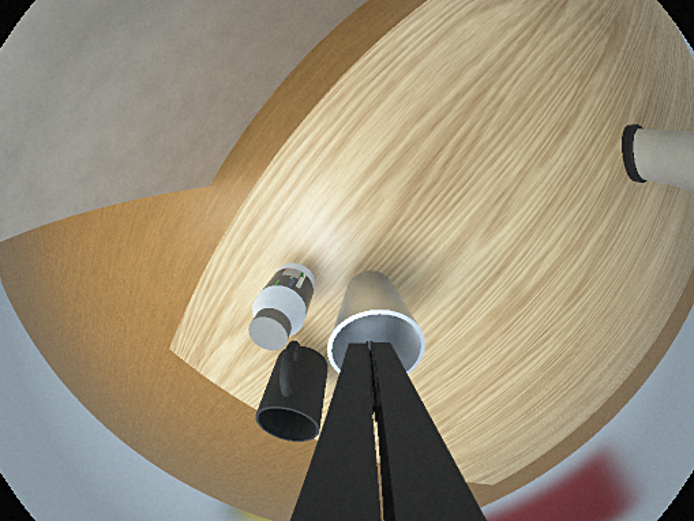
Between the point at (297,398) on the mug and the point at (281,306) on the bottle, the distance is 10 cm.
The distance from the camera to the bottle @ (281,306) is 18.2 cm.
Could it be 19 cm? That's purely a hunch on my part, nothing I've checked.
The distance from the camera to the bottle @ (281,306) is 18.2 cm.
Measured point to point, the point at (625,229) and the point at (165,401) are 240.6 cm apart.
